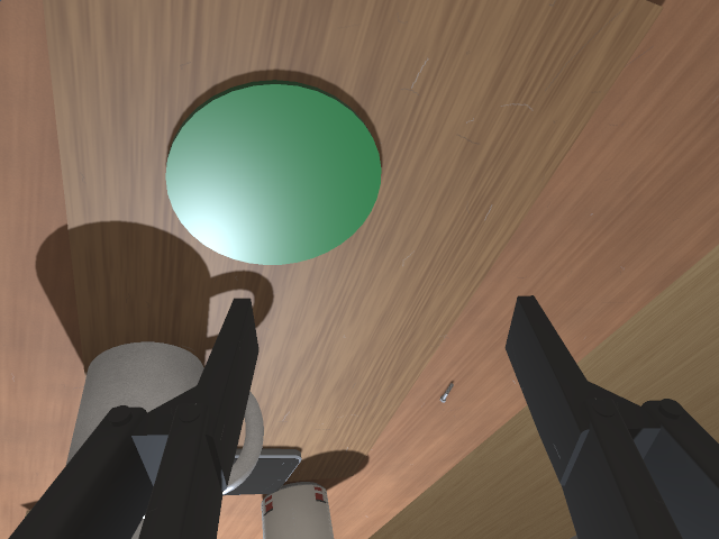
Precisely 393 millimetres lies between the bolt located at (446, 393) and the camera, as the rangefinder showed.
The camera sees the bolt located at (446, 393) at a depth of 393 millimetres.
